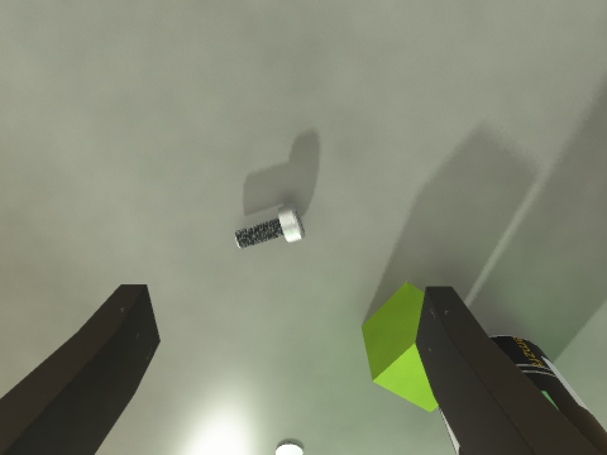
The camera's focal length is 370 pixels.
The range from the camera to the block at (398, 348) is 18.5 centimeters.
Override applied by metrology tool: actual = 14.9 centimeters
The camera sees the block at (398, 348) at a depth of 14.9 centimeters.
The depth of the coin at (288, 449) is 22.1 centimeters.
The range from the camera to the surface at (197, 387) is 20 centimeters.
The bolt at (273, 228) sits 14.6 centimeters from the camera.
